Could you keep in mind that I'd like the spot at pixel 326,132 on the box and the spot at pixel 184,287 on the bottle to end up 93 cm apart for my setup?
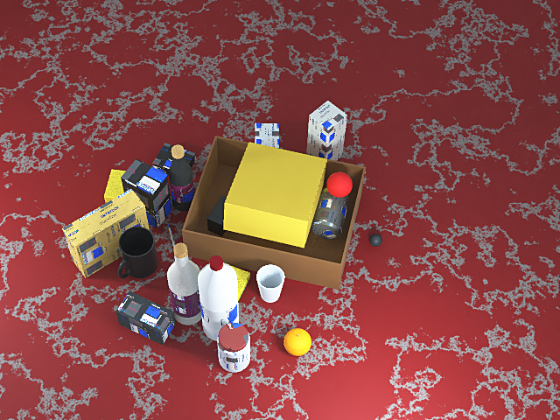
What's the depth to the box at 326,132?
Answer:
243 cm from the camera.
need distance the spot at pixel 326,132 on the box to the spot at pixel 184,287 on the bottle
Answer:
~57 cm
